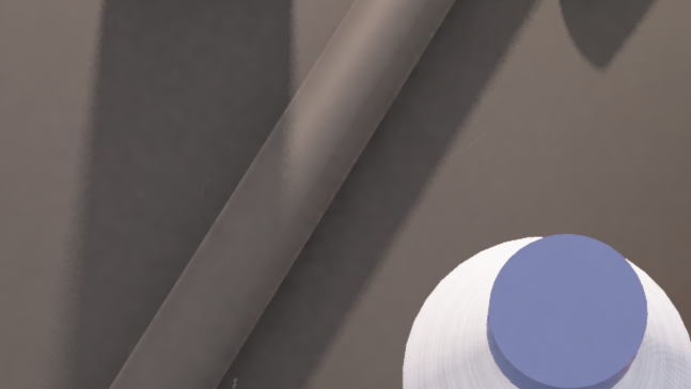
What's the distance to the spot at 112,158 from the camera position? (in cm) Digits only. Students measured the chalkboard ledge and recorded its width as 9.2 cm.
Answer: 57
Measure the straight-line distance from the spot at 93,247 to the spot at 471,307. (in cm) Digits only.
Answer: 18.8
